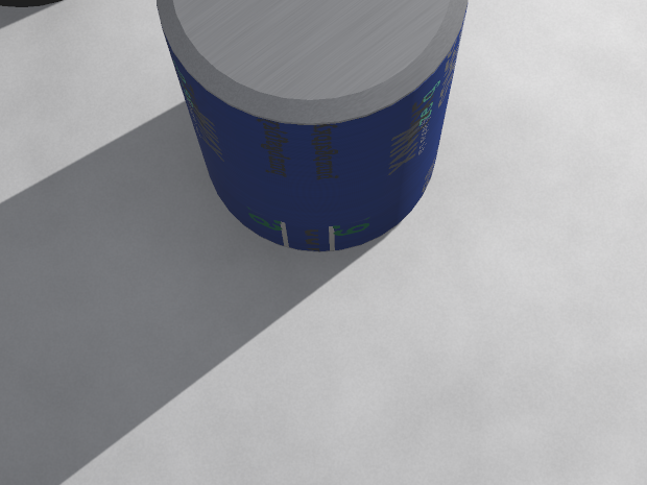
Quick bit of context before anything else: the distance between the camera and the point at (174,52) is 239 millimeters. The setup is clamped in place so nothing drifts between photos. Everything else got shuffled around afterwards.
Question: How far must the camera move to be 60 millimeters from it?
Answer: 179 millimeters

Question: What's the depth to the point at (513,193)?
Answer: 330 millimeters

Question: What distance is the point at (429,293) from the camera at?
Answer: 322 millimeters

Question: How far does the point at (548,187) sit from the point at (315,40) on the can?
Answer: 119 millimeters

